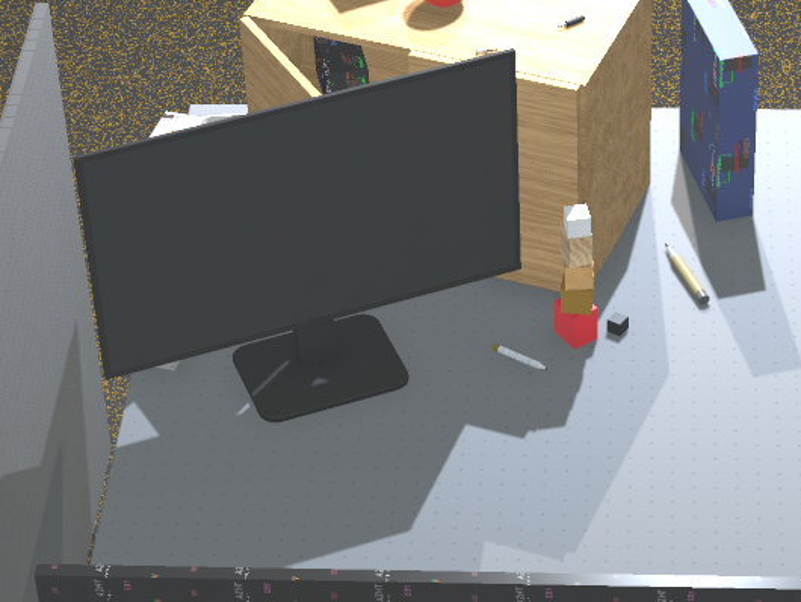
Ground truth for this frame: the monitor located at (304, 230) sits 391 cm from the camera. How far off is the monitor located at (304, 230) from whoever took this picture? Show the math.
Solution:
Distance ~ 391.0 cm (given)
There's nothing to calculate: the depth is 391.0 cm.
